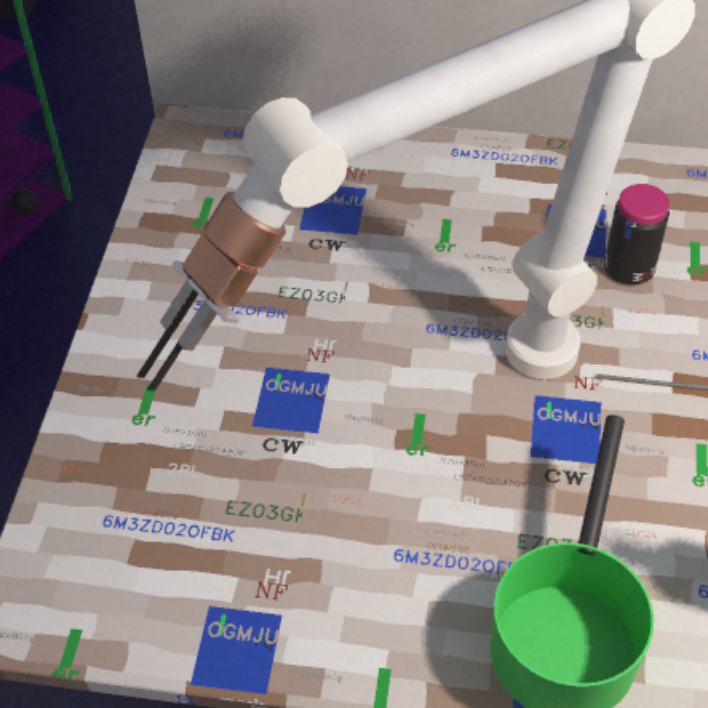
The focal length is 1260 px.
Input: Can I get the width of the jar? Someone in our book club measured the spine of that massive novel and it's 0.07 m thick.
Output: approx. 0.07 m
